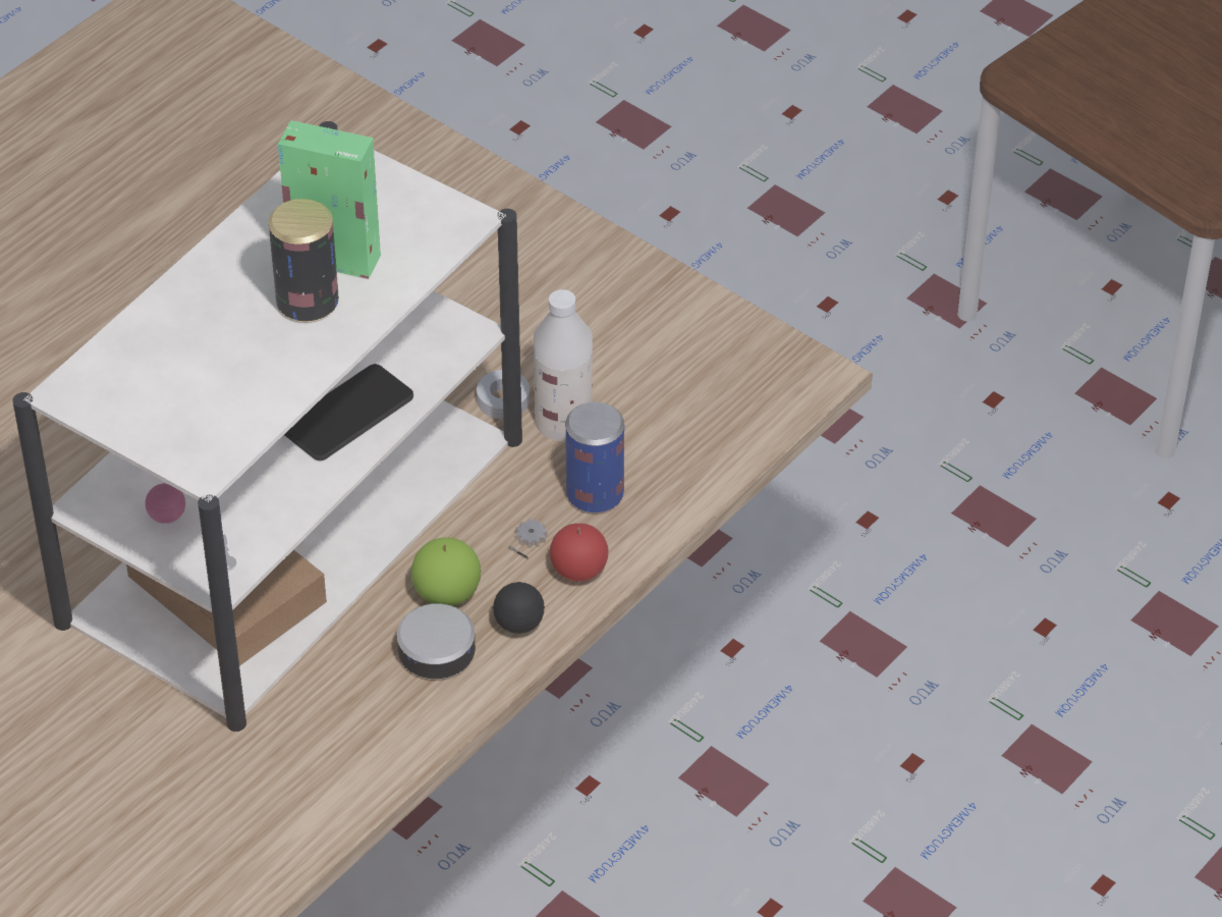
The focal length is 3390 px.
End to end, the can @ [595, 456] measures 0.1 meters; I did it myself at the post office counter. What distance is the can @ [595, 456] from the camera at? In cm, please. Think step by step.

True span ≈ 10.0 cm (from the question)
Endpoints: (594, 402), (594, 513)
Span in pixels = 513 − 402 = 111 px
Distance = focal length × true span ÷ span in pixels = 3390 × 10.0 ÷ 111 = 305.4 cm
